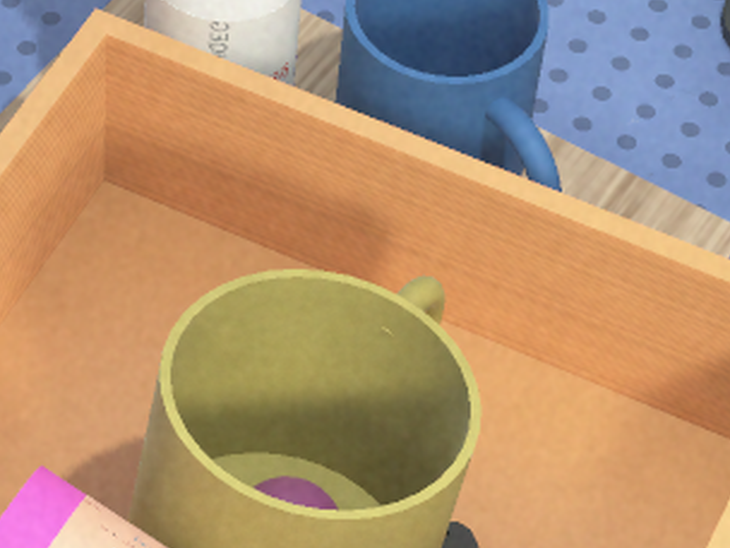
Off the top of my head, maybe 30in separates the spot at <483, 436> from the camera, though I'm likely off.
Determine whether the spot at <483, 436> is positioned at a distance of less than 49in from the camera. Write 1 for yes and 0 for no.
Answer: 1
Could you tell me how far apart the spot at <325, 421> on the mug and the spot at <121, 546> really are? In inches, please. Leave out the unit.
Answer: 4.8
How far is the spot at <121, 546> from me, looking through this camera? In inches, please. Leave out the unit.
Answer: 31.2
